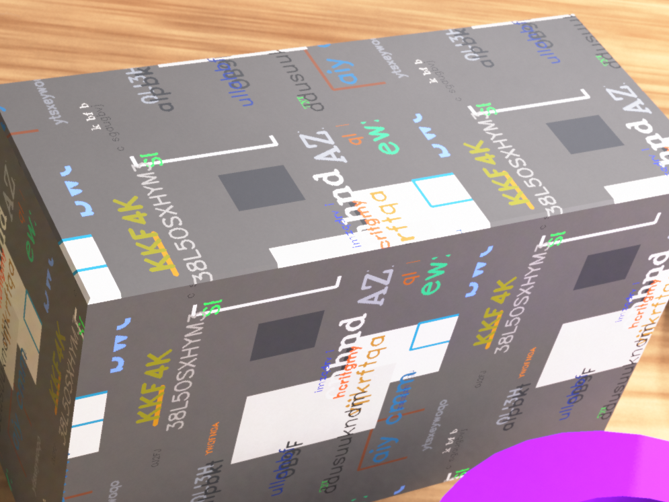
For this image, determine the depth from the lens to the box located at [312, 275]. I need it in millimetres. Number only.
325
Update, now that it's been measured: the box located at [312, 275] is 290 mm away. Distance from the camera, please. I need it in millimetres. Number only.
290
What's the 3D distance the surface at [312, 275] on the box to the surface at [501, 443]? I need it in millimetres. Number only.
98
